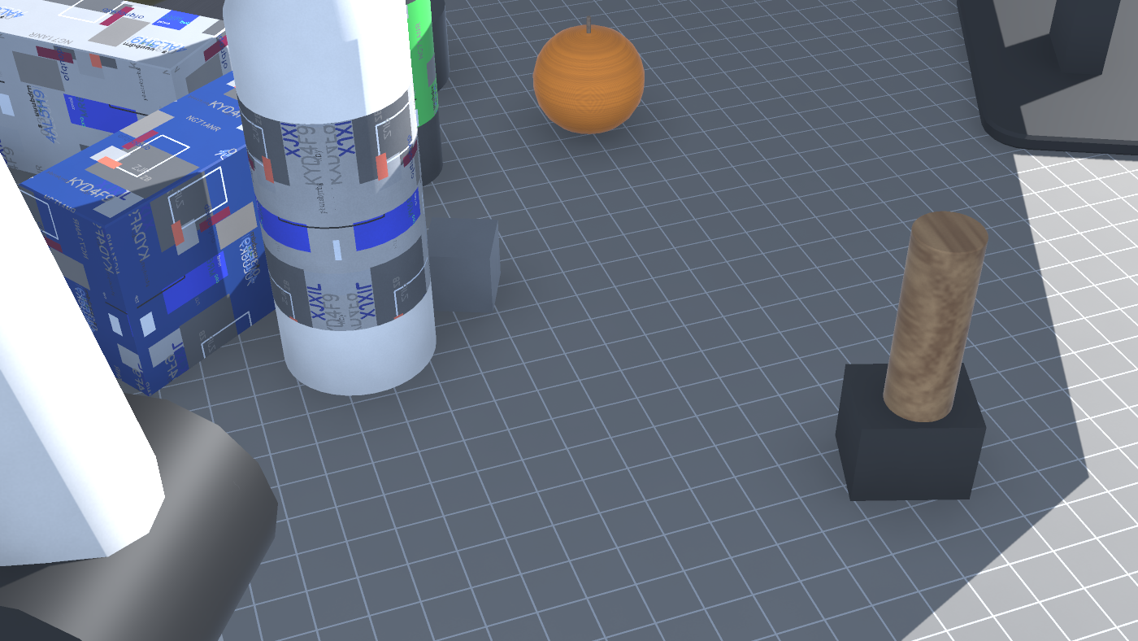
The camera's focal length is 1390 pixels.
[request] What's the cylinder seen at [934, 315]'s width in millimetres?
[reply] About 29 mm
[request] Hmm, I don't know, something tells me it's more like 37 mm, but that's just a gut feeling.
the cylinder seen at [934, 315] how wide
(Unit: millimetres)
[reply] About 29 mm
